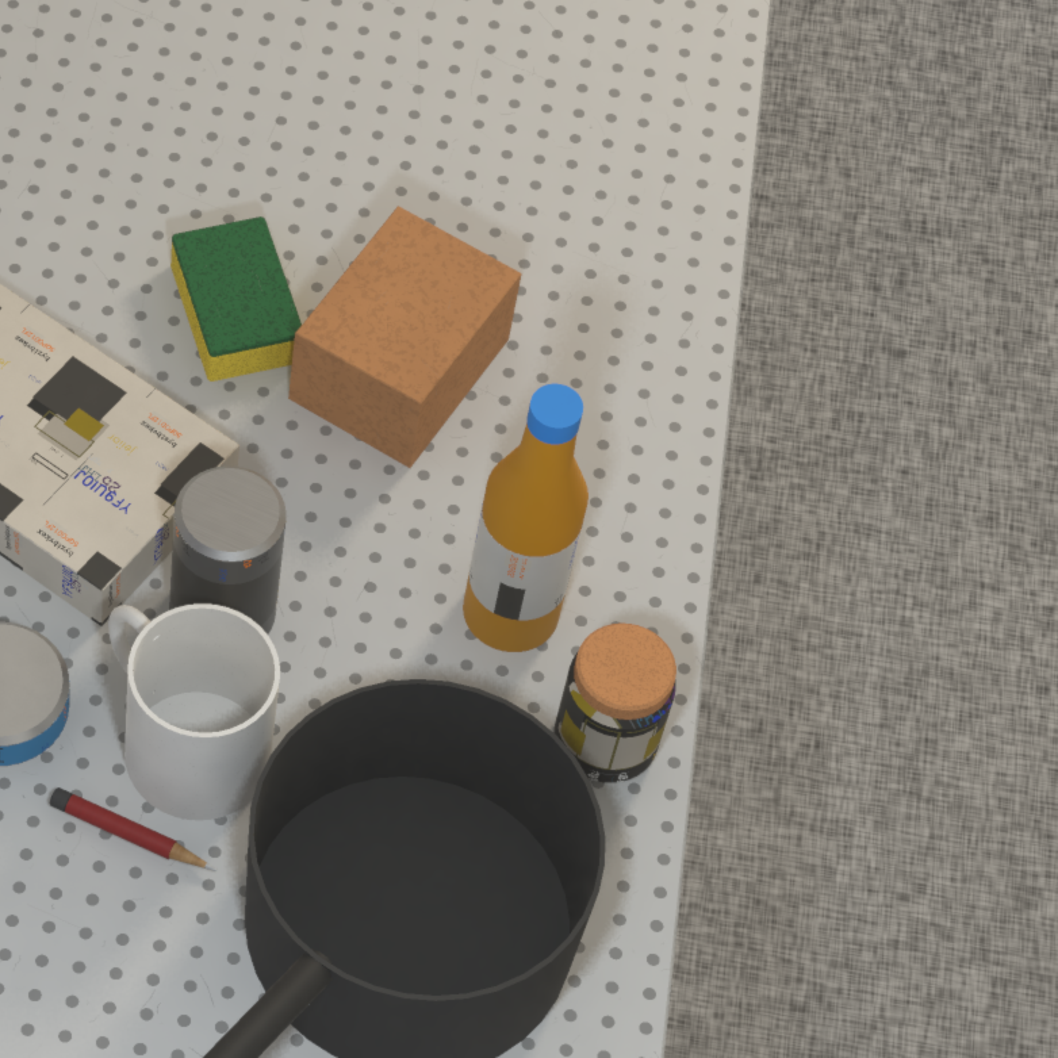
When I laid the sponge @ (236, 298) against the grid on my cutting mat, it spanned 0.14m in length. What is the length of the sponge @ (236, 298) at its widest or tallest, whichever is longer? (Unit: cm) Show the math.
Physical size = 14.0 cm (from the question)
There's nothing to calculate: the length is 14.0 cm.
